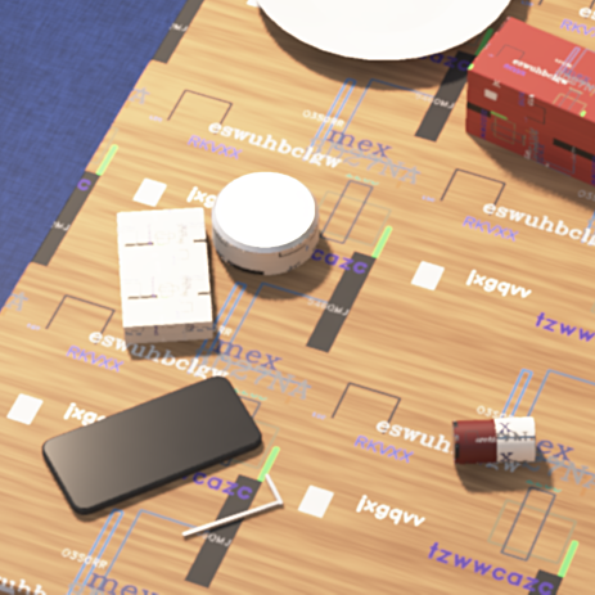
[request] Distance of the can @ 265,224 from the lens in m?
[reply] 2.89 metres
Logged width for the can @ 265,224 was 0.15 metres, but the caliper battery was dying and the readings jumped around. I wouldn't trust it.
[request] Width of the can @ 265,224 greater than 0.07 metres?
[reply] Yes
